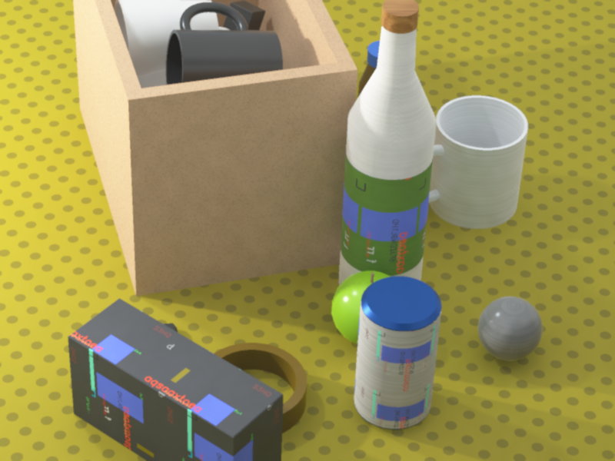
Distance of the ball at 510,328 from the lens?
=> about 1.52 m
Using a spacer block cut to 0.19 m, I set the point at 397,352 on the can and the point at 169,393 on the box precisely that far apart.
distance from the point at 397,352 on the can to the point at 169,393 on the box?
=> 0.19 m
